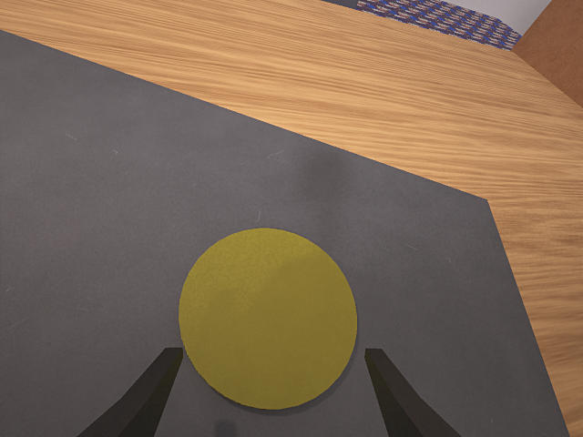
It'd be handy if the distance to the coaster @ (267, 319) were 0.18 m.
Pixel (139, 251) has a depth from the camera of 0.167 m.
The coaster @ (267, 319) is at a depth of 0.159 m.
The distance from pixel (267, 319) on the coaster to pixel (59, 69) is 0.269 m.
